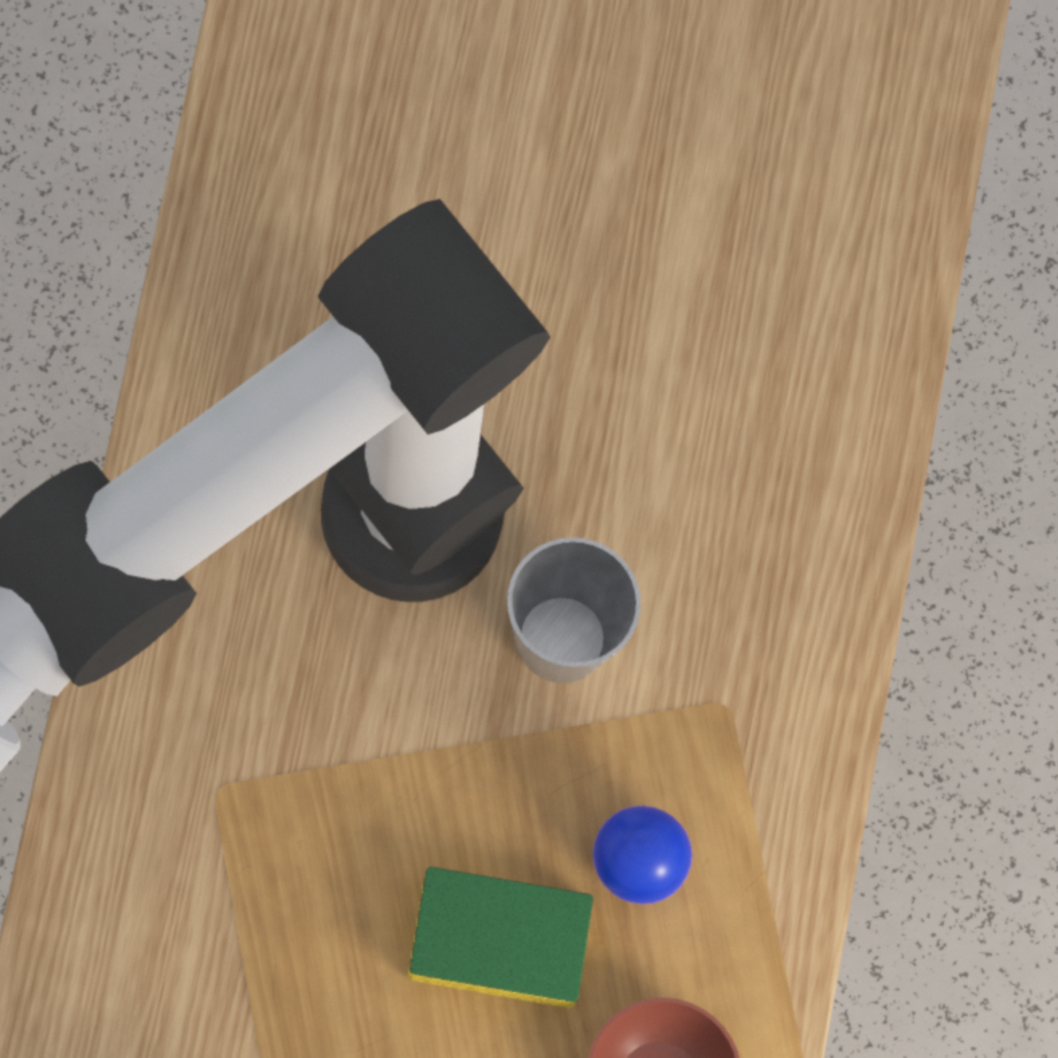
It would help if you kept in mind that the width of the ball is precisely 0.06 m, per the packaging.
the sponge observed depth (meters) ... 3.11
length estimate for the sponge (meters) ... 0.11
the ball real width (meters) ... 0.06
